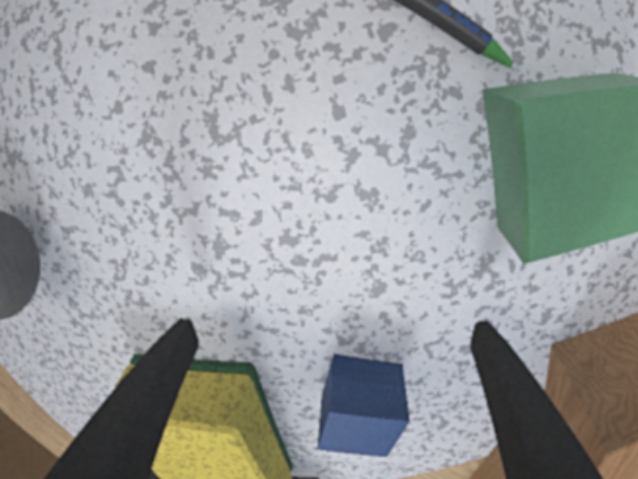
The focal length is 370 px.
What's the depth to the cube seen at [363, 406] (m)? About 0.116 m.
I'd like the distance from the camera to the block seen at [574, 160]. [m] About 0.069 m.
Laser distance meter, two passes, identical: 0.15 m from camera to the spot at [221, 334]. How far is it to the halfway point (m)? 0.075 m.
